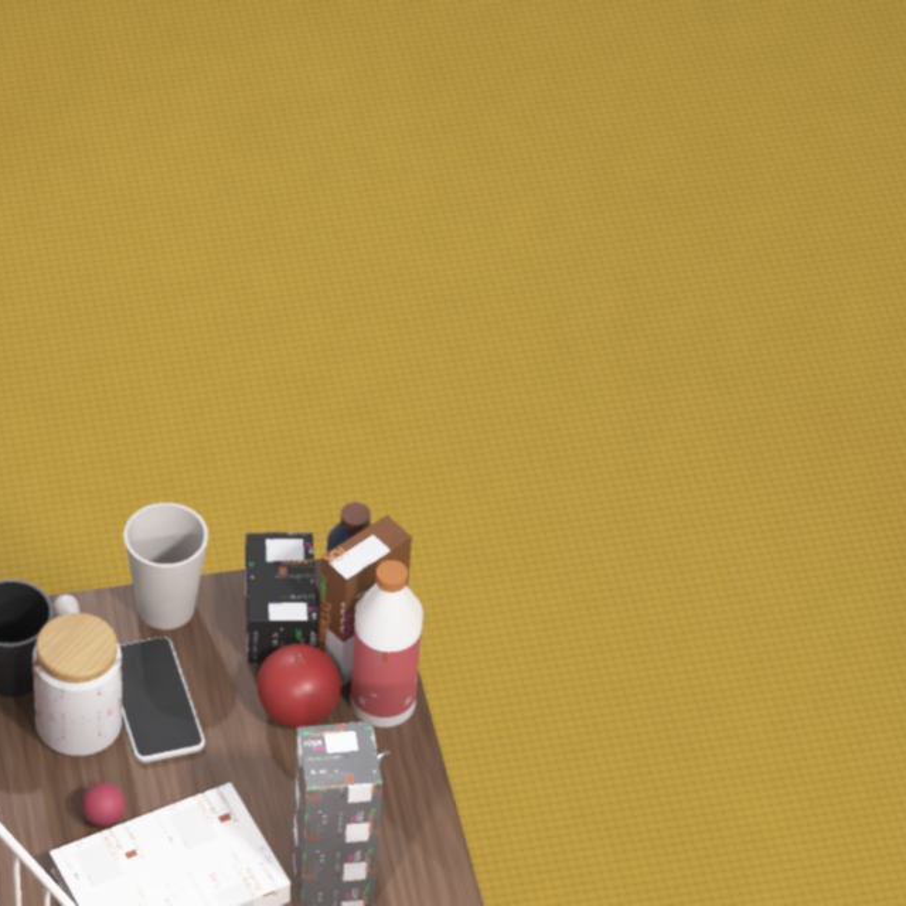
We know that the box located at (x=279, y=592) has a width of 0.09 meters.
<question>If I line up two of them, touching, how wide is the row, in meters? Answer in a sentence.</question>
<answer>It works out to 0.18 meters.</answer>
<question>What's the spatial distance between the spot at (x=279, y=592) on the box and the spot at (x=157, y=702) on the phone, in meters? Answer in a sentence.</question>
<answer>It comes to 0.21 meters.</answer>
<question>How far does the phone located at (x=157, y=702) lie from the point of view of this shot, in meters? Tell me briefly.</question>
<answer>Depth: 4.76 meters.</answer>
